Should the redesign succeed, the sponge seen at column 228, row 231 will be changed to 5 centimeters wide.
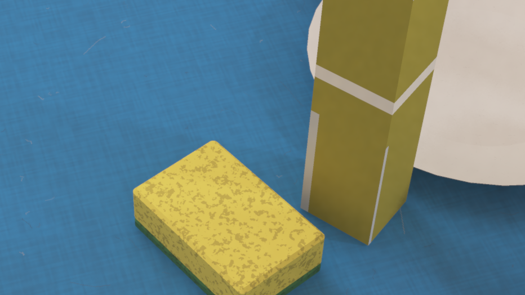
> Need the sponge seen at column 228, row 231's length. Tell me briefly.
It's 9 centimeters long.
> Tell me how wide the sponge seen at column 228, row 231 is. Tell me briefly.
That'd be about 6 centimeters.
